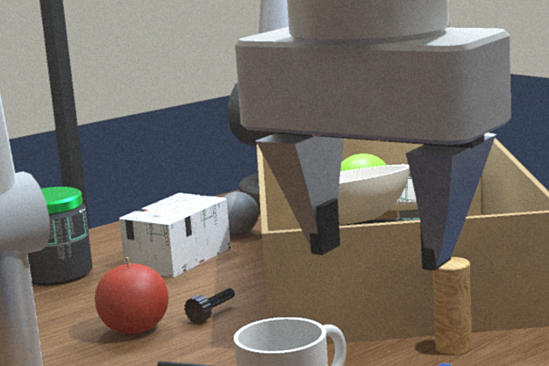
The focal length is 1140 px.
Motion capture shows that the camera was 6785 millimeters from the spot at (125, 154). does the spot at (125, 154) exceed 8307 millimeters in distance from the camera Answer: no
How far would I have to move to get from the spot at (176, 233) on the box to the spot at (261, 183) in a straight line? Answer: about 176 millimeters
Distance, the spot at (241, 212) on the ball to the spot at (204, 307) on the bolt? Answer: about 384 millimeters
